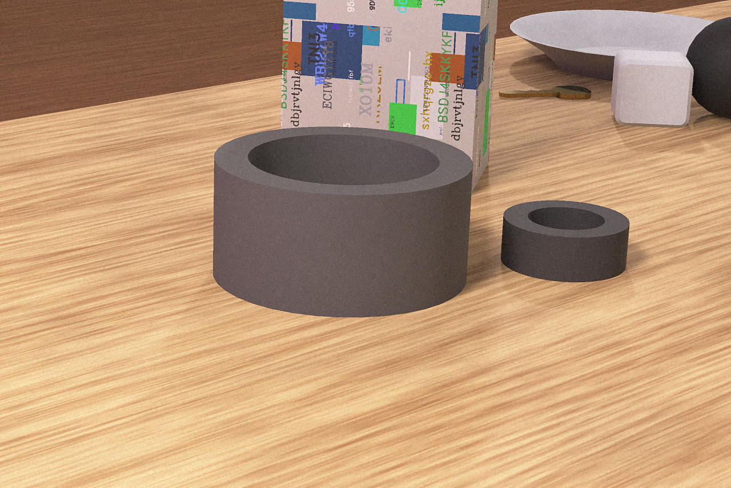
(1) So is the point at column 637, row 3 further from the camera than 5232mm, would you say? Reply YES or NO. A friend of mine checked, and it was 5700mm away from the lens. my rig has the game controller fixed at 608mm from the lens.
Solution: YES
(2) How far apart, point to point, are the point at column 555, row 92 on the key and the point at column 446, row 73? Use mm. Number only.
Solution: 271
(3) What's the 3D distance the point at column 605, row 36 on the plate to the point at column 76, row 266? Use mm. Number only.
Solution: 649
